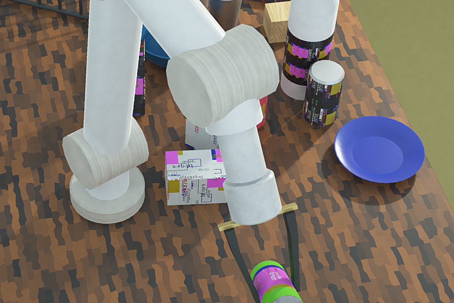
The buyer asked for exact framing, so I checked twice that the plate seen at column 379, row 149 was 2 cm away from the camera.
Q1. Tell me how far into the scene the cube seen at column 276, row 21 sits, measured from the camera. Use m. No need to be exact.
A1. approximately 2.2 m

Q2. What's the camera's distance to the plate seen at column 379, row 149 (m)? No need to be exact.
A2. That 2 cm doesn't fit this picture. I'd estimate 2 m.

